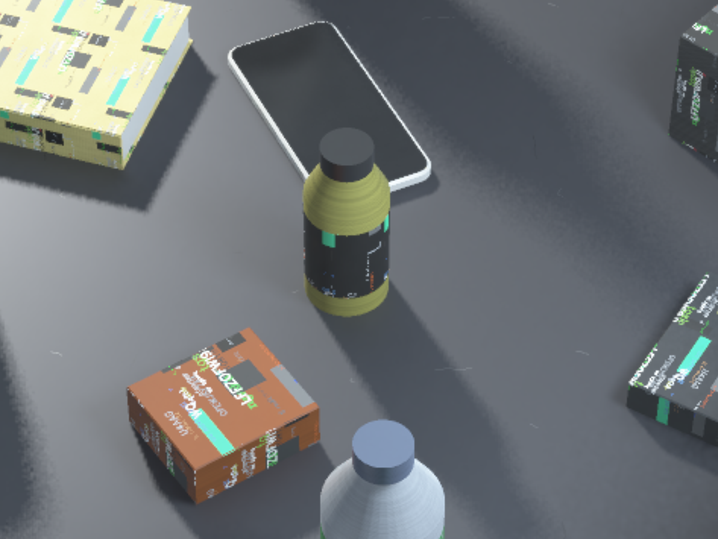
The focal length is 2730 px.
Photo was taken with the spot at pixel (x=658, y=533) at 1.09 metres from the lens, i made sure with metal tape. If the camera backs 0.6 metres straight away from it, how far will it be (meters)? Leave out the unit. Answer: 1.69
